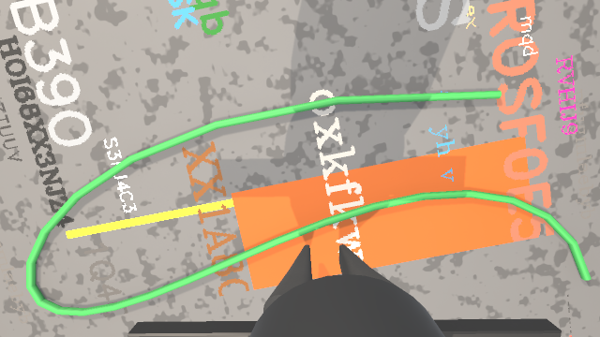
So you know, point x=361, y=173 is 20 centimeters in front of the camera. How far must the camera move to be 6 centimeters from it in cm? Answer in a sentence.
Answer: It works out to 14 centimeters.
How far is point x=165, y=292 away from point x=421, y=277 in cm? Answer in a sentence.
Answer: From point x=165, y=292 to point x=421, y=277 it is 19.5 centimeters.
